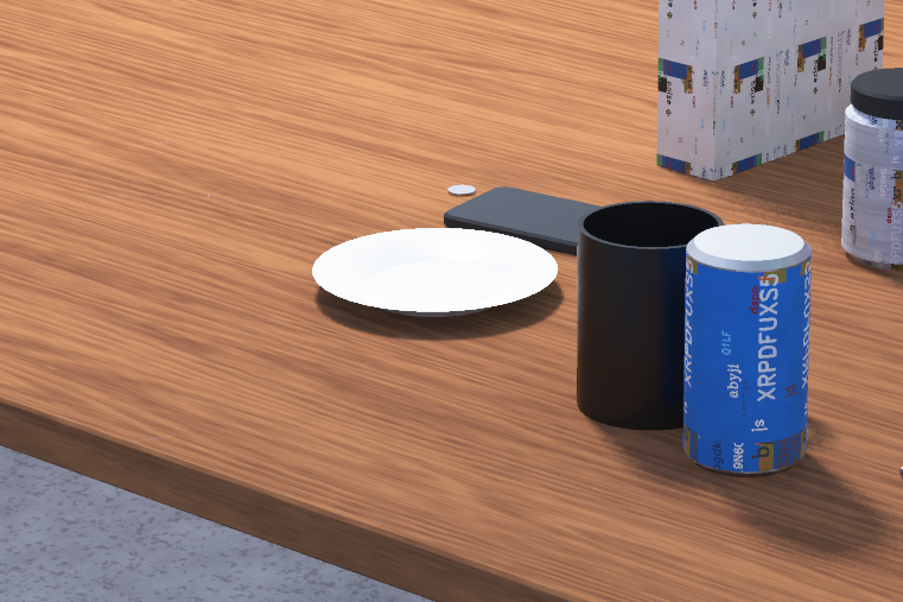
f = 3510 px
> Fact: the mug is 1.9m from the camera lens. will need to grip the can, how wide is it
0.07m
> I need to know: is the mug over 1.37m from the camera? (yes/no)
yes
